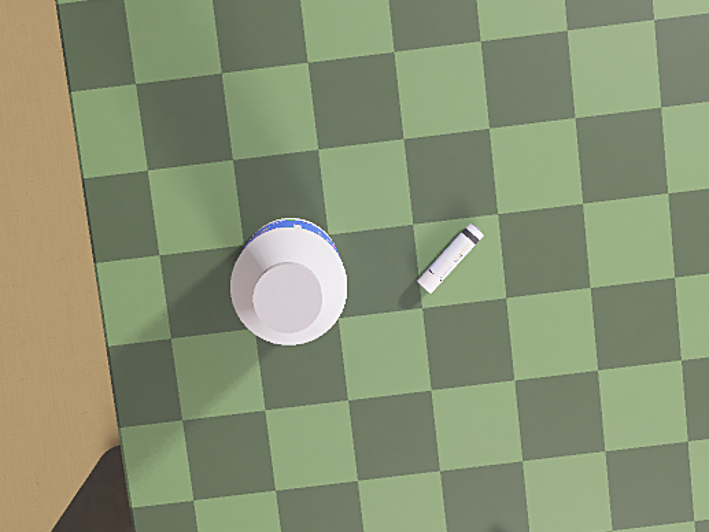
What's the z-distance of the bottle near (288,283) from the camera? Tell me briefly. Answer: Maybe 0.414 m.
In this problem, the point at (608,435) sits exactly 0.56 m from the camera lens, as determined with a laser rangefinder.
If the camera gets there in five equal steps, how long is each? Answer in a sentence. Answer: That comes to 0.112 m.
